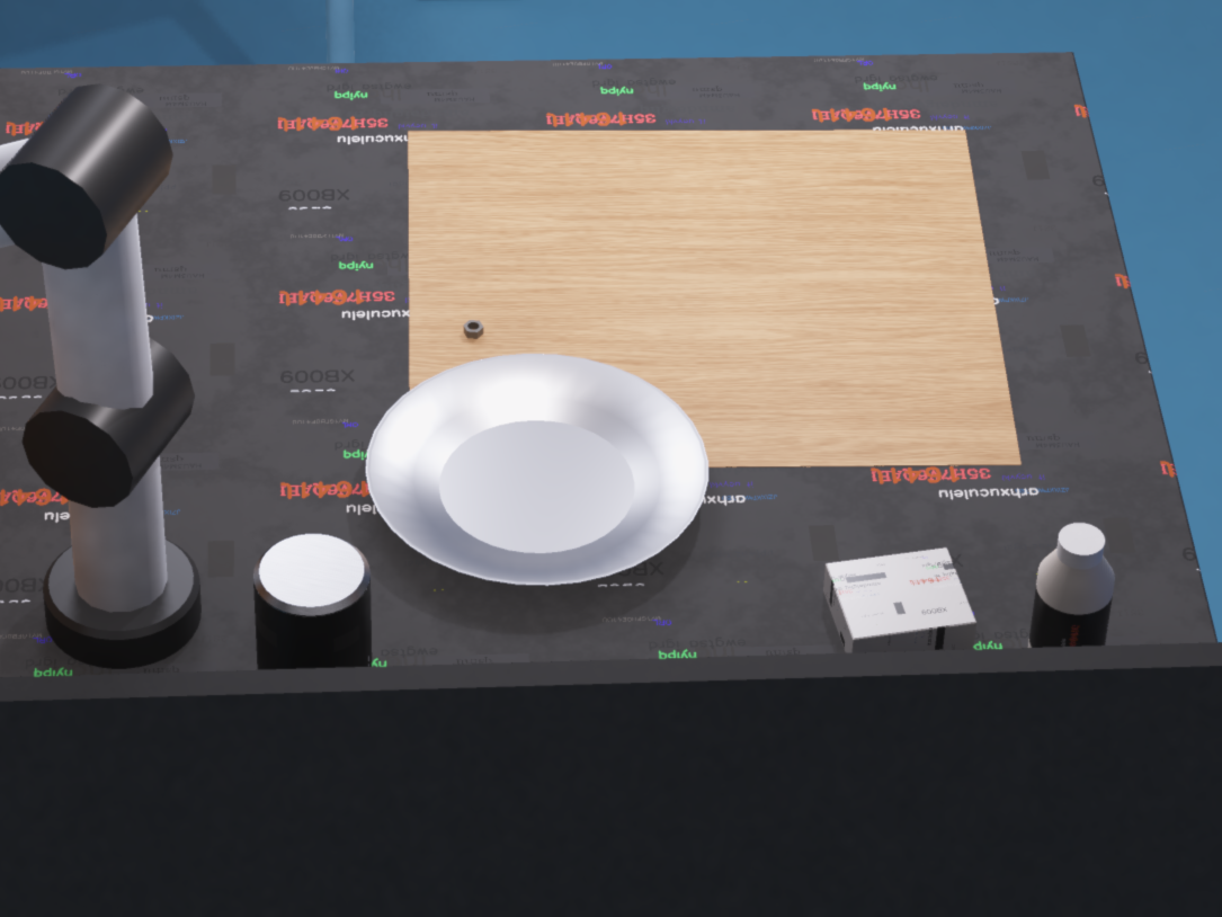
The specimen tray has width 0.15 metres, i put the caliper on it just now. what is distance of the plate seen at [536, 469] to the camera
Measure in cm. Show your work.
Real span ≈ 23.3 cm
Opposite edges: (366, 469), (706, 469)
Apparent span = 706 - 366 = 340 px
Focal length ≈ 4100 px
Distance from the camera = focal length × real span / apparent span = 4100 × 23.3 / 340 = 281.0 cm
